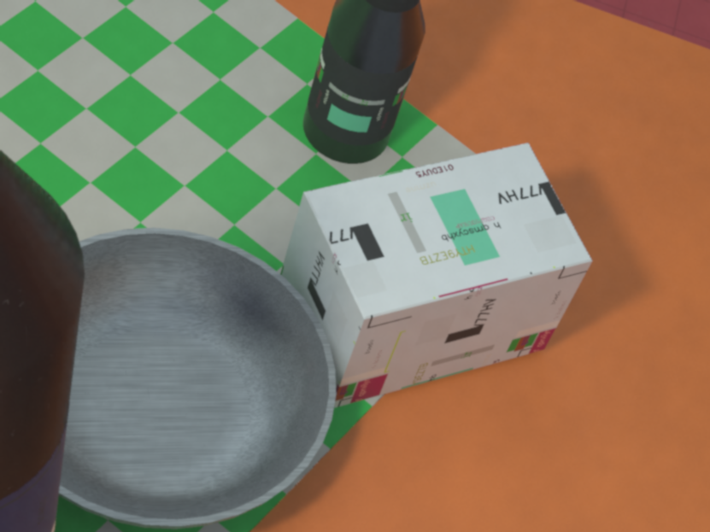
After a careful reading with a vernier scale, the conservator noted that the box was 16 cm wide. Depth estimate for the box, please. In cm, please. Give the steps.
Physical size: about 16.0 cm, as given
Endpoints: (308, 303), (574, 228)
Size in pixels = sqrt((574 - 308)^2 + (303 - 228)^2) = 276 px
Focal length: about 1780 px
Depth = focal length * physical size / size in pixels = 1780 * 16.0 / 276 = 103.2 cm
